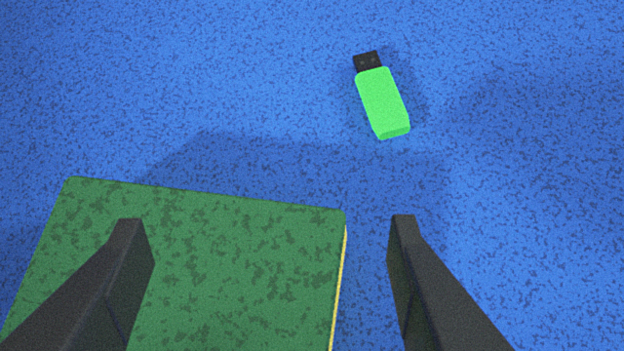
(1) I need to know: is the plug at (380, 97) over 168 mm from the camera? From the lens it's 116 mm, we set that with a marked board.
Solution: No
